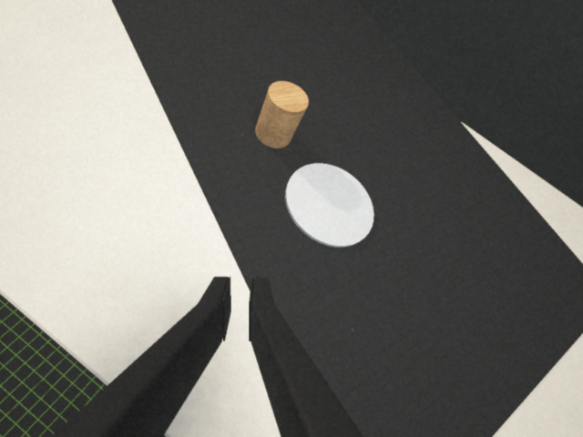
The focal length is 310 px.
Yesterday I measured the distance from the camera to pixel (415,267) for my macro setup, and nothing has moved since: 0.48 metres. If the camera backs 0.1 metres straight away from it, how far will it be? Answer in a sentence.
It works out to 0.58 metres.

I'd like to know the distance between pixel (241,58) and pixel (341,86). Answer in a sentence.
I get 0.204 metres.

